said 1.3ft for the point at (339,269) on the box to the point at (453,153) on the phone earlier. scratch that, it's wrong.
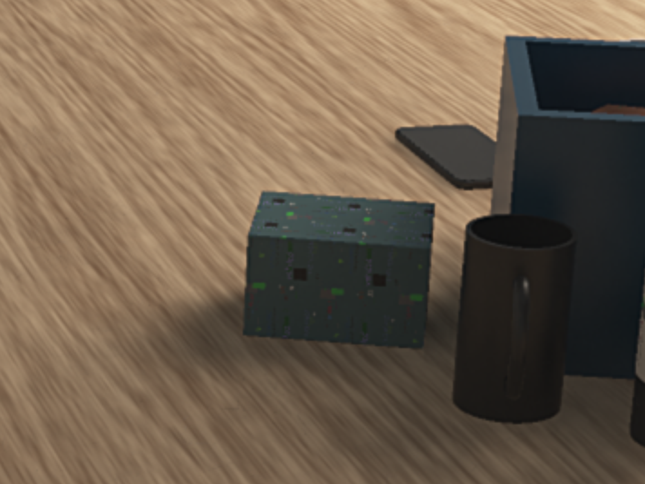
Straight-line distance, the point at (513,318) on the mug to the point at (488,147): 1.9ft.
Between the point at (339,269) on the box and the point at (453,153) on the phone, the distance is 1.4ft.
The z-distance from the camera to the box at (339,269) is 5.1ft.
